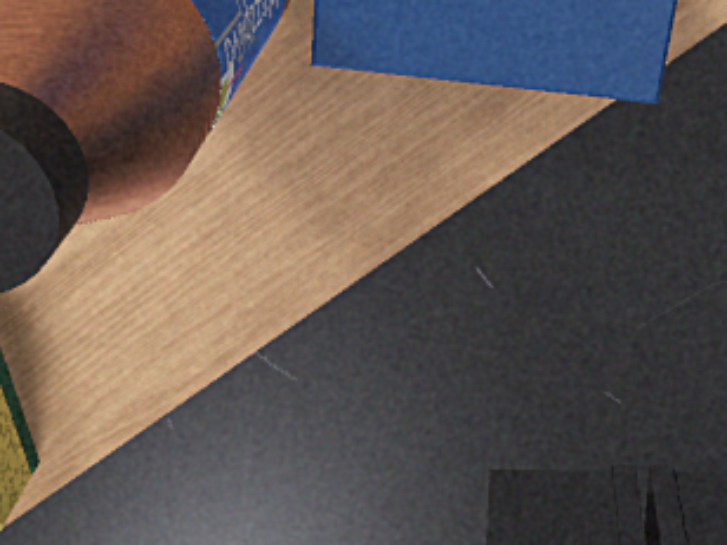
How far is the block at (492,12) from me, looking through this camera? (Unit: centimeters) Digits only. 26.8
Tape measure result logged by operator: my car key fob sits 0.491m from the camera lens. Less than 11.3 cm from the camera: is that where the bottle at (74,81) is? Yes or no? No.
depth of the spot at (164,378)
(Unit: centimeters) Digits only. 36.6
